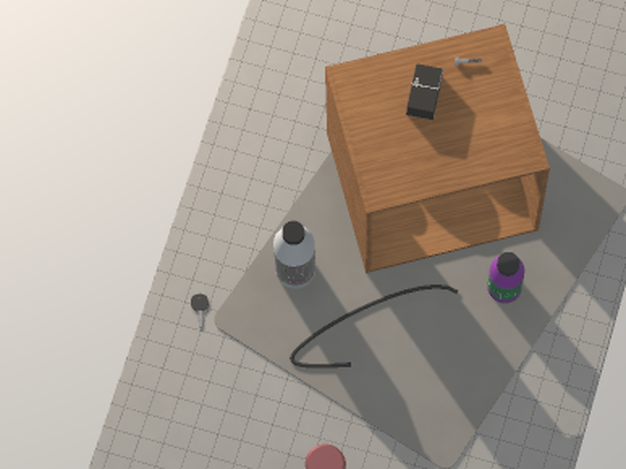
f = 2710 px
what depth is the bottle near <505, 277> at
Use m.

3.63

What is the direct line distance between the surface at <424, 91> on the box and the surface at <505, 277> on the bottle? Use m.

0.29

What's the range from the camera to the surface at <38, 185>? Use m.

4.67

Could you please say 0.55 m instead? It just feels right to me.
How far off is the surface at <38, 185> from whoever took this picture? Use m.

4.67

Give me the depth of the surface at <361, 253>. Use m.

3.71

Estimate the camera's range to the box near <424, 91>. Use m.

3.53

